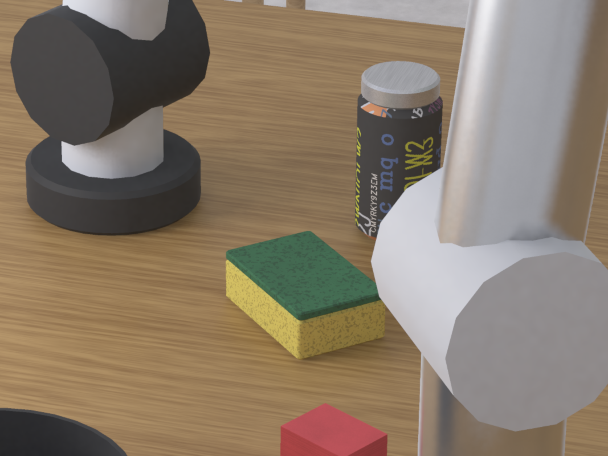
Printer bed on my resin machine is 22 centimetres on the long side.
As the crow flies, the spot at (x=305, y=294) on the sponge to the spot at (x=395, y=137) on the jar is 16 centimetres.
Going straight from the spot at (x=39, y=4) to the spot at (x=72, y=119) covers 45 centimetres.
